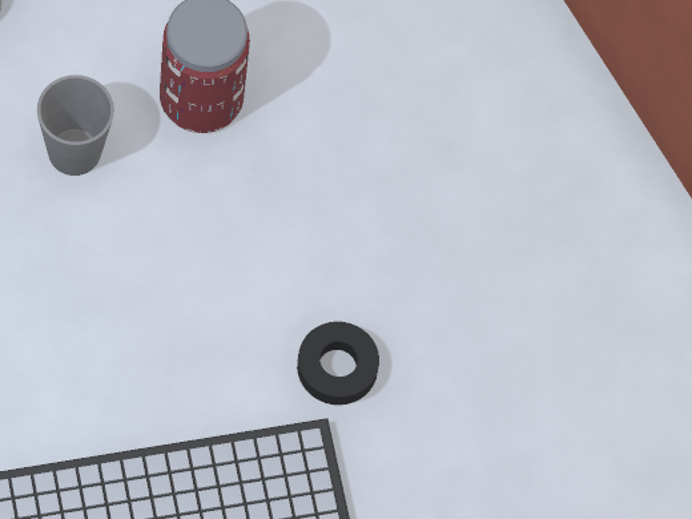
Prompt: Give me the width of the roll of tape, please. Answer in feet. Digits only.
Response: 0.2

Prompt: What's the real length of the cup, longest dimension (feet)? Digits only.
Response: 0.3

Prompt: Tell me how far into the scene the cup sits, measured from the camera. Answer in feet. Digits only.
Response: 12.3

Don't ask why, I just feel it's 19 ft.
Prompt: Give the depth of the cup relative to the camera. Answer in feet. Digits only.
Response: 12.3

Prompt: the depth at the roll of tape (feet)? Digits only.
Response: 11.9

